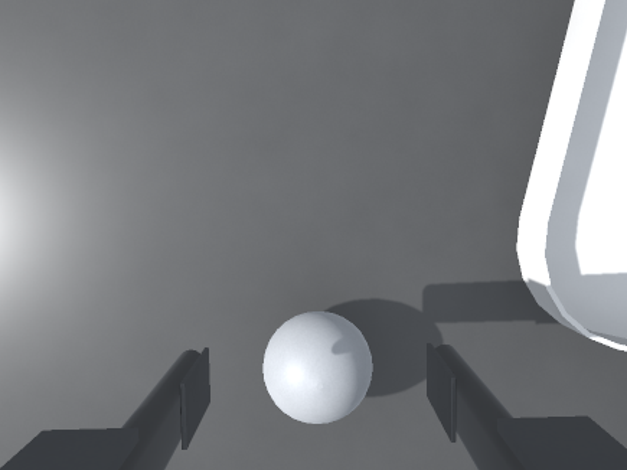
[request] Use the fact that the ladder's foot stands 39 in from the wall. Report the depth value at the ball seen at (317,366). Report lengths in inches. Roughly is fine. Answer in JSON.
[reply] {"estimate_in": 7}
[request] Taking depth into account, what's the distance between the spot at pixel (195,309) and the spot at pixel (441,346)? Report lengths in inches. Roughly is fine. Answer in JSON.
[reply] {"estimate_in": 5}
